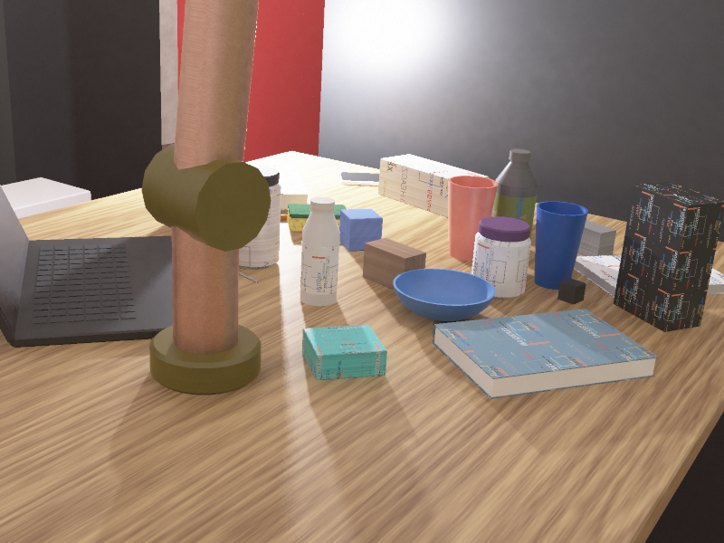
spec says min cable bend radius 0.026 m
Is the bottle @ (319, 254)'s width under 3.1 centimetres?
no
